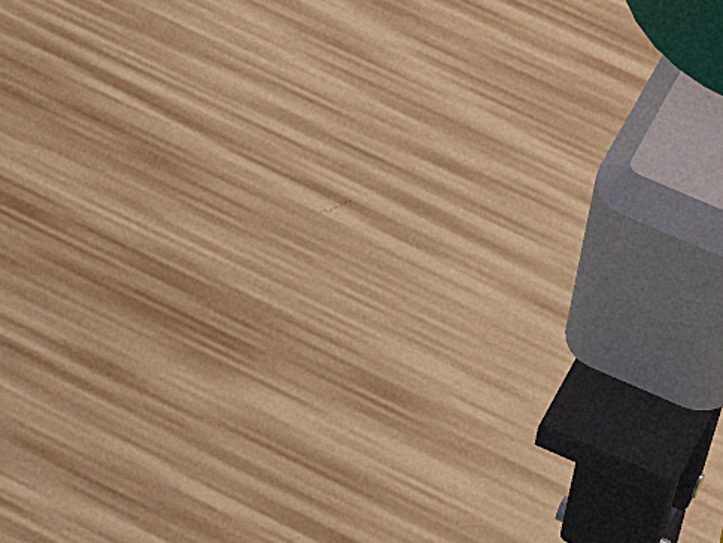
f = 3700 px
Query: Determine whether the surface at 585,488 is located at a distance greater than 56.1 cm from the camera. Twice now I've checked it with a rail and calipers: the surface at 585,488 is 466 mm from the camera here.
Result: No
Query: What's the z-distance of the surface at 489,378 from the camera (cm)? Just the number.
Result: 75.9
